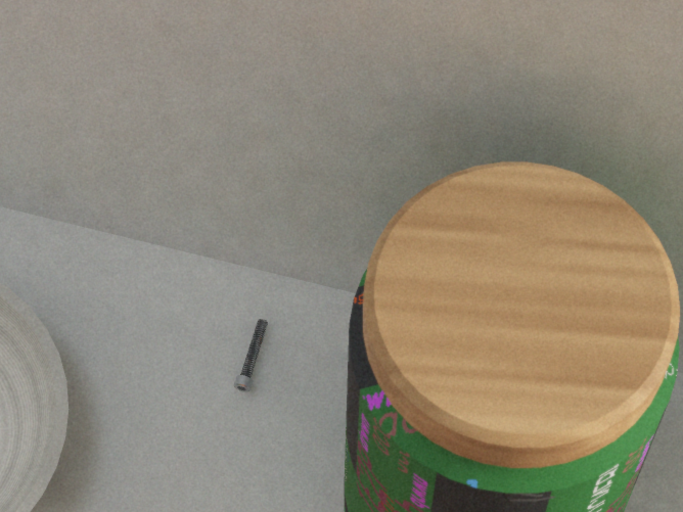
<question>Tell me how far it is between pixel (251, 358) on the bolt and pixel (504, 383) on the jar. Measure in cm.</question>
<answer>14.6</answer>
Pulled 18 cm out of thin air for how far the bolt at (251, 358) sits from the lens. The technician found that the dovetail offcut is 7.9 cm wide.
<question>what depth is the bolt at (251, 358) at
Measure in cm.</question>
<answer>51.7</answer>
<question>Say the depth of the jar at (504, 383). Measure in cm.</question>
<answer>38.2</answer>
